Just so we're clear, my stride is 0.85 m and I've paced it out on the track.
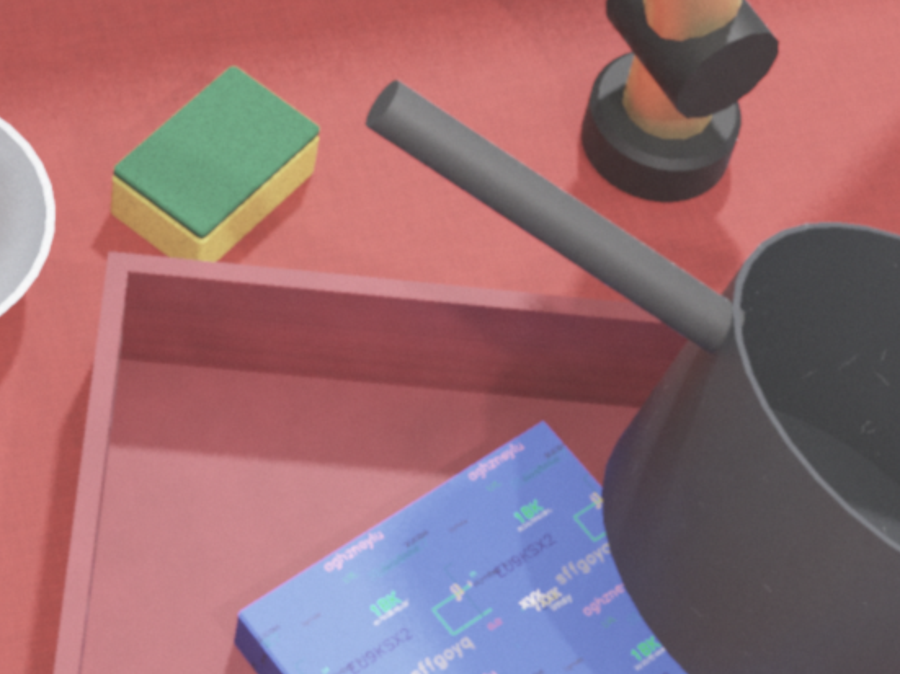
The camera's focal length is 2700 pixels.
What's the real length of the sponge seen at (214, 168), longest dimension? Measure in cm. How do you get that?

Distance from the camera ~ 129.7 cm
Opposite edges: (141, 235), (285, 103)
Size in the image = sqrt((285 - 141)**2 + (235 - 103)**2) = 195 px
True size = distance from the camera * size in the image / focal length = 129.7 * 195 / 2700 = 9.4 cm
